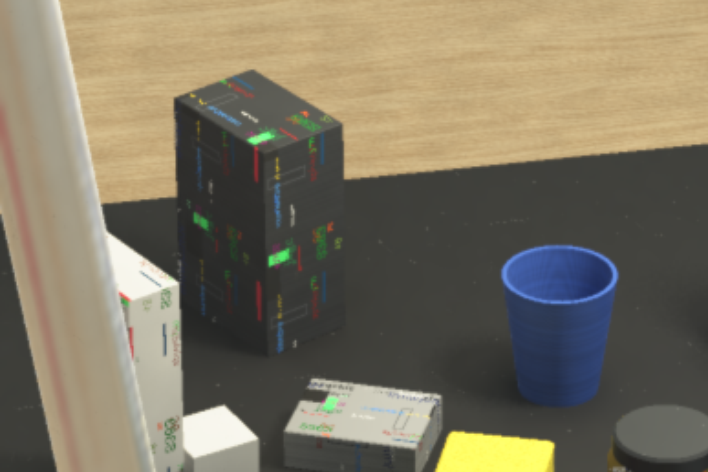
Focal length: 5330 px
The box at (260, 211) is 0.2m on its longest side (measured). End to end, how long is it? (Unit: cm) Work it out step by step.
Real size = 20.0 cm, as given
Answer: 20.0 cm
